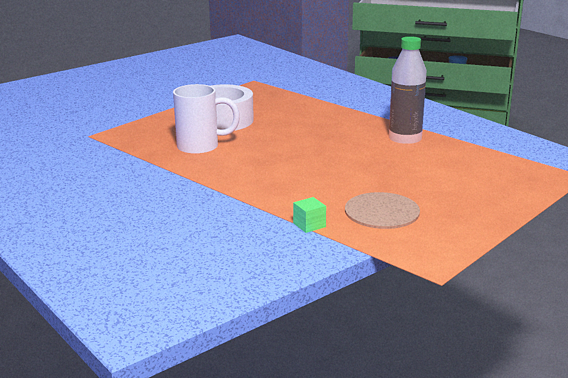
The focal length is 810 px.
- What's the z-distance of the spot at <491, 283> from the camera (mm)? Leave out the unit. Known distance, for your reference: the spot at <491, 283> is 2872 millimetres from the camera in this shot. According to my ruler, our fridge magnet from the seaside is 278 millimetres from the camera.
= 2872
